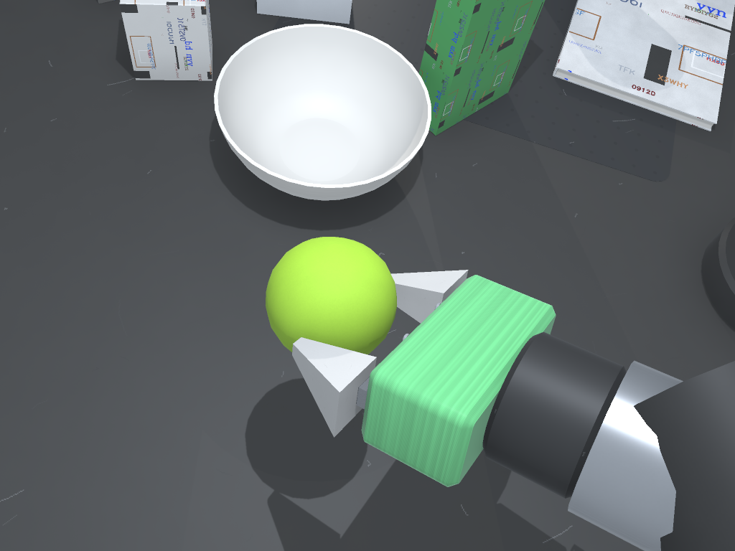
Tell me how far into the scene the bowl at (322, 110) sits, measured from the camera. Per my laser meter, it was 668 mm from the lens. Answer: 668 mm
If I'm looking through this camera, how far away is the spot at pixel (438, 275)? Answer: roughly 415 mm
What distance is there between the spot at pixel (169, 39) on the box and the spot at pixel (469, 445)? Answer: roughly 472 mm
